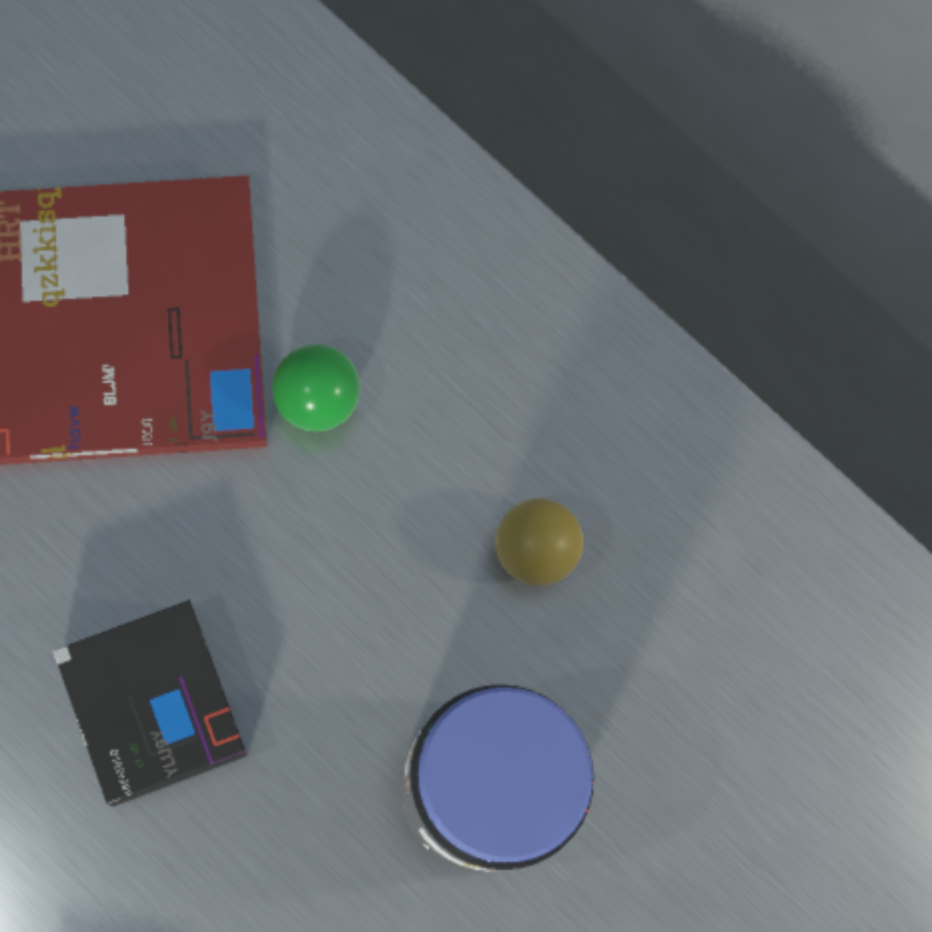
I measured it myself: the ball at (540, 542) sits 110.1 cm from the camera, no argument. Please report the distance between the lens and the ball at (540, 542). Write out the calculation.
Distance from the camera = 110.1 cm, as given
There's nothing to calculate: the depth is 110.1 cm.
